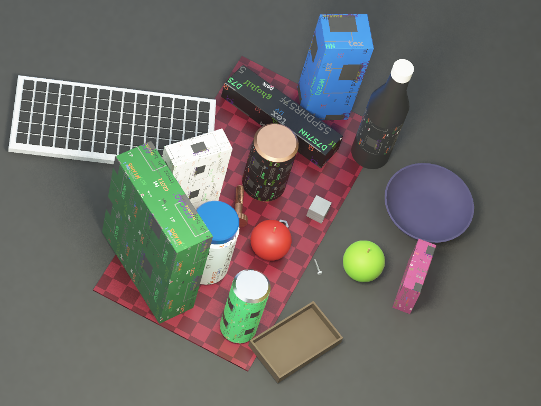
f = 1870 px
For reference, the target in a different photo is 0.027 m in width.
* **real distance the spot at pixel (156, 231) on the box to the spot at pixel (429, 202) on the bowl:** 0.5 m.
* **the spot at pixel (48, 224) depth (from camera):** 2.7 m.
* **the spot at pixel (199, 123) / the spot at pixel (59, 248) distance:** 0.3 m.
